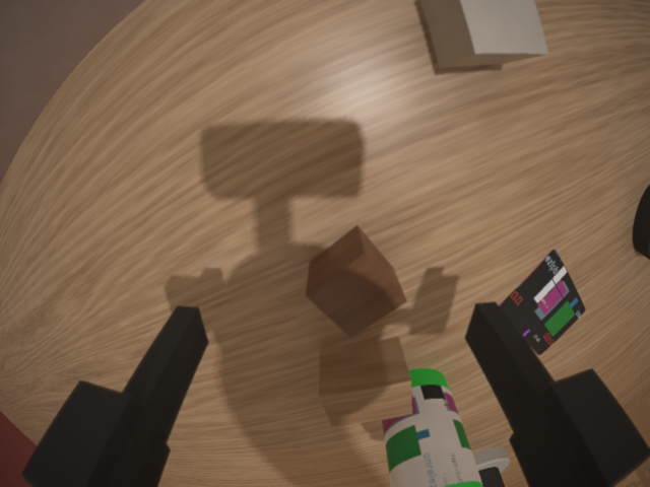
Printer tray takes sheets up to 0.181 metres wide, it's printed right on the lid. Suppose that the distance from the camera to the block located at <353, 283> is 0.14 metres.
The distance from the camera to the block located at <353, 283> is 0.14 metres.
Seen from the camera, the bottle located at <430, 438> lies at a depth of 0.156 metres.
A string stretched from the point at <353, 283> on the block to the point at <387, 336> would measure 0.084 metres.
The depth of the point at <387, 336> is 0.201 metres.
